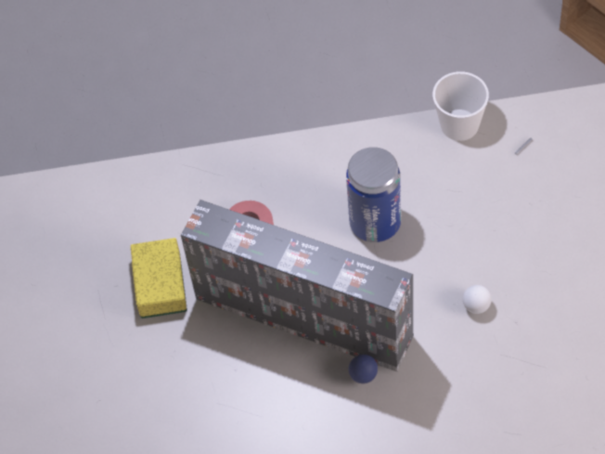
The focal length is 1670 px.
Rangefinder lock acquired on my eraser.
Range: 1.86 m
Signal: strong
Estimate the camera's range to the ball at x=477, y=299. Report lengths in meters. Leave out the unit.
2.3
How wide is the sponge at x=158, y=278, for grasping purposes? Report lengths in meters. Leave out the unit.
0.07
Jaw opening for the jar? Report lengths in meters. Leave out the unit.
0.07
